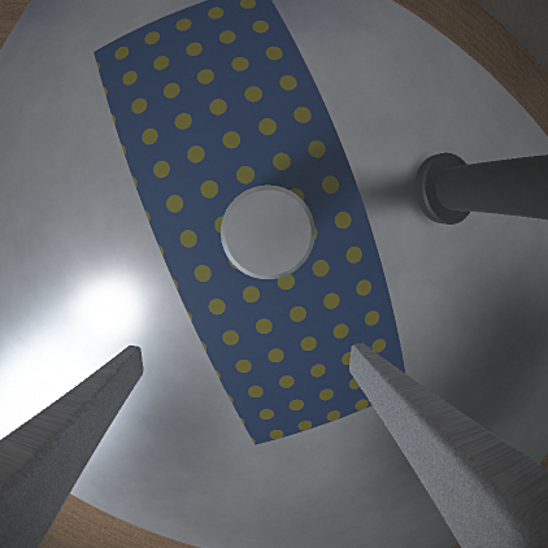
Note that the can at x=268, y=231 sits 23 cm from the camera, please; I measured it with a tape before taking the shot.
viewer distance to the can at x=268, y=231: 23 cm
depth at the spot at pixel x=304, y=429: 40.9 cm
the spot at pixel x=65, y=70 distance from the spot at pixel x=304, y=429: 61.6 cm
